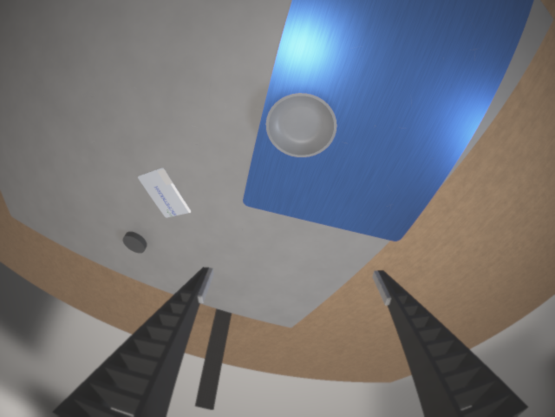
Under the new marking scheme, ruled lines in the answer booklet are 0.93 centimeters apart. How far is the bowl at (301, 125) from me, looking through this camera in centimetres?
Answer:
Approximately 28.1 centimeters
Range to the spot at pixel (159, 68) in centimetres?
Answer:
Approximately 24.6 centimeters
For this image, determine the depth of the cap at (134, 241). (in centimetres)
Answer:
Approximately 43.9 centimeters
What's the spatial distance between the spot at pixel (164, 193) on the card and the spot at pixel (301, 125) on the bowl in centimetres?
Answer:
Approximately 22.7 centimeters
